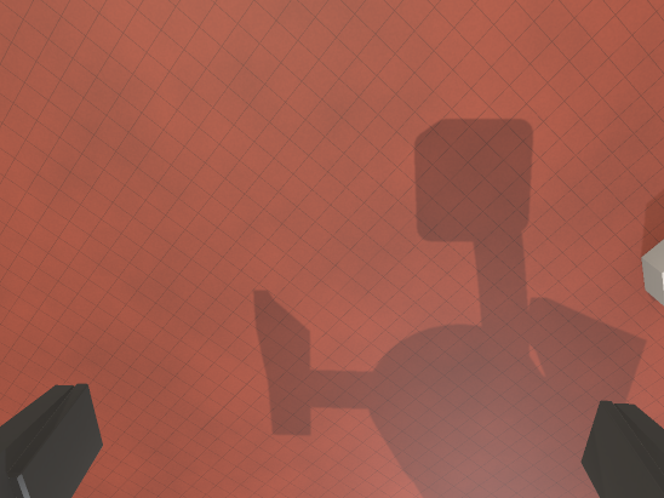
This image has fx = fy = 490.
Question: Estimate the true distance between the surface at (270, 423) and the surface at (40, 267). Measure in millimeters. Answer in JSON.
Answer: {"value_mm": 117}

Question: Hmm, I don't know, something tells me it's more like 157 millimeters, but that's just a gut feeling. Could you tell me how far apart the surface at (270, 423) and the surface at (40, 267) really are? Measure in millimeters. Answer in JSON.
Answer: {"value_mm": 117}

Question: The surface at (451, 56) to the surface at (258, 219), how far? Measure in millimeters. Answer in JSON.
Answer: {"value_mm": 86}

